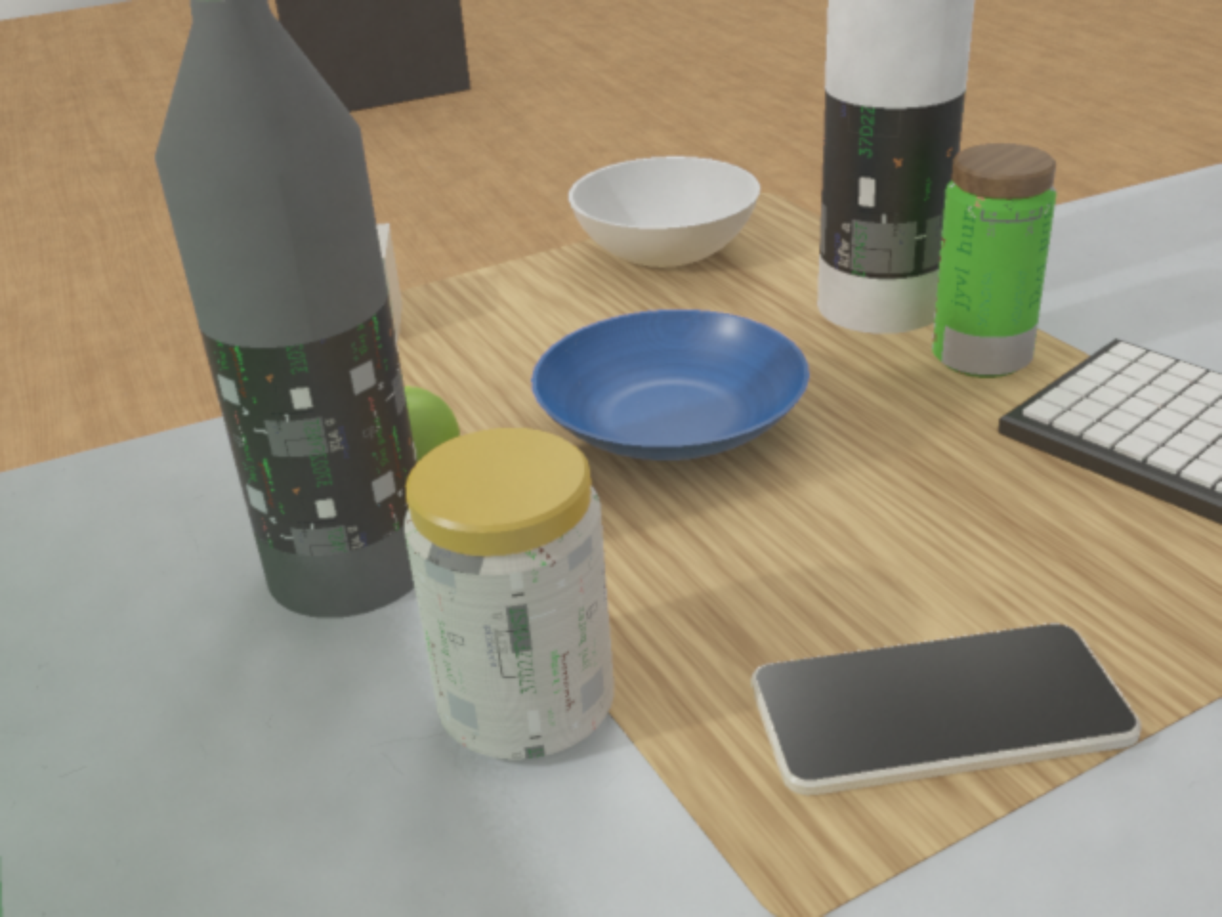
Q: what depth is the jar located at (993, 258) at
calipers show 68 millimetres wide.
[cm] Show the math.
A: Real span = 6.8 cm (from the question)
Endpoints: (941, 252), (1045, 267)
Span in pixels = sqrt((1045 - 941)^2 + (267 - 252)^2) = 105 px
Focal length: about 1260 px
Depth = focal length * real span / span in pixels = 1260 * 6.8 / 105 = 81.6 cm
